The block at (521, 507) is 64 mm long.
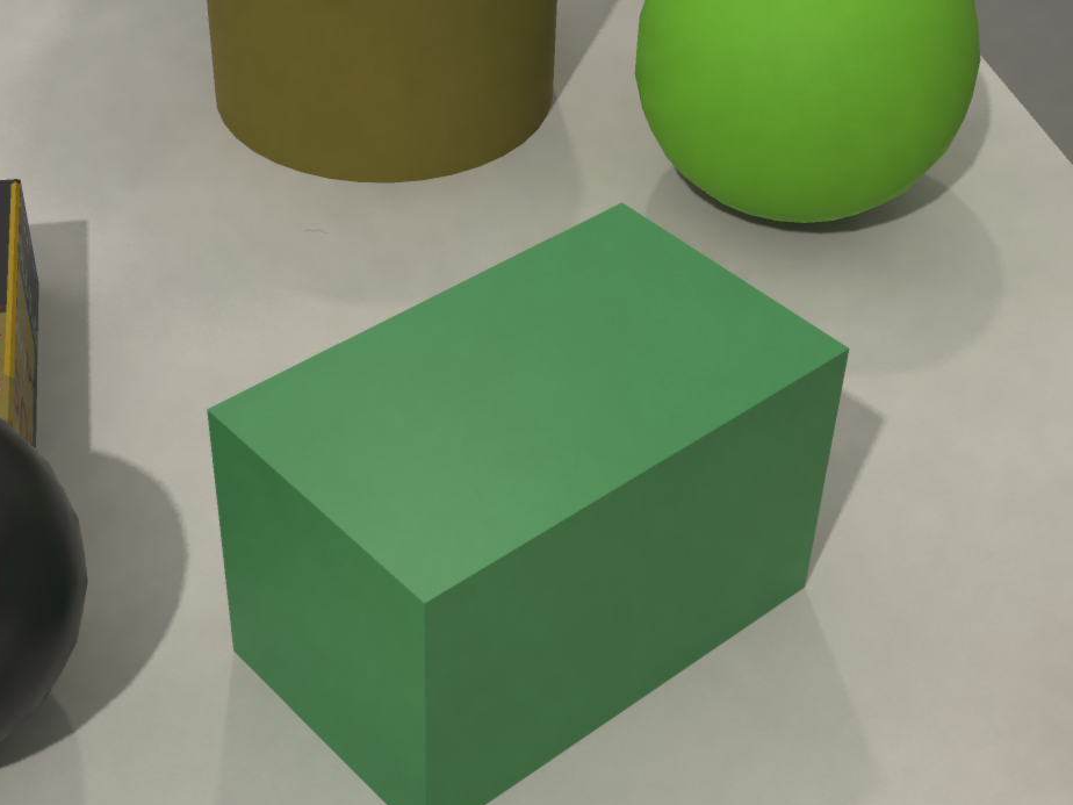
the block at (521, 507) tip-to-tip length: 64 mm
